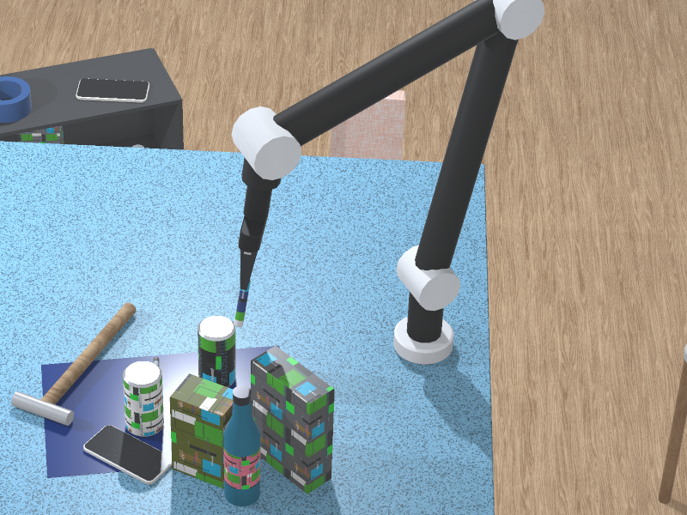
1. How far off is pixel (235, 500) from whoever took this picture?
3.25m
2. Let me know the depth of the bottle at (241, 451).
3.18m
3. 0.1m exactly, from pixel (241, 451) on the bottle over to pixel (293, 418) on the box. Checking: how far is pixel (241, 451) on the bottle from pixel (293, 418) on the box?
0.1m
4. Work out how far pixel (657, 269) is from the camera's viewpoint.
4.99m
